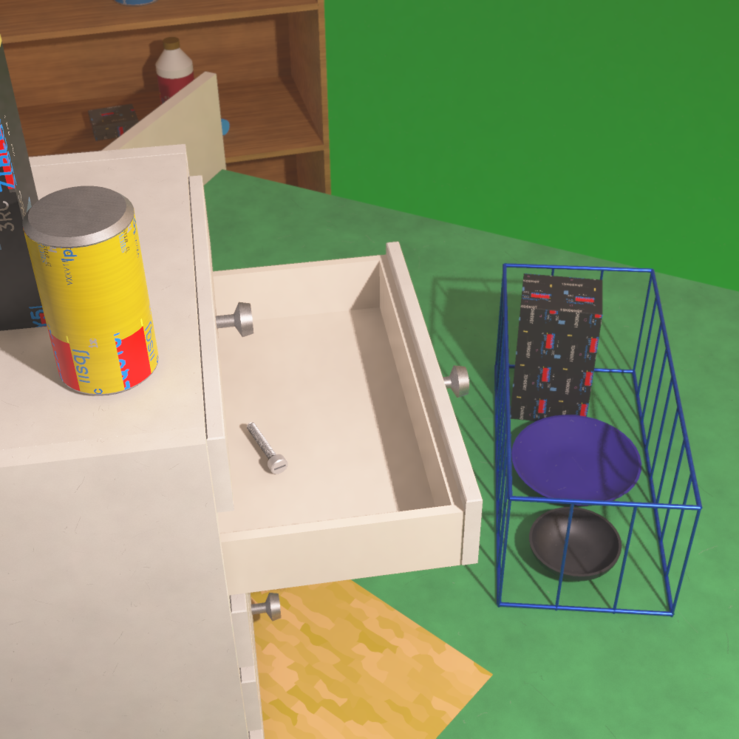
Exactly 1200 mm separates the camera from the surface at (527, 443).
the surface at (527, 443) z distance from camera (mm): 1200
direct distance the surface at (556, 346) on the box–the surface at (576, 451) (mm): 119
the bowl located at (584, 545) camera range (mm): 1105
